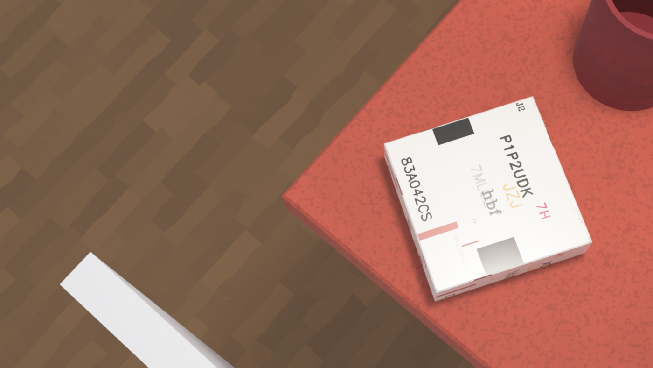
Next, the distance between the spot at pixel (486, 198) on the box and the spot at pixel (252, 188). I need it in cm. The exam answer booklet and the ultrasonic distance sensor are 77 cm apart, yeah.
Roughly 76.2 cm.
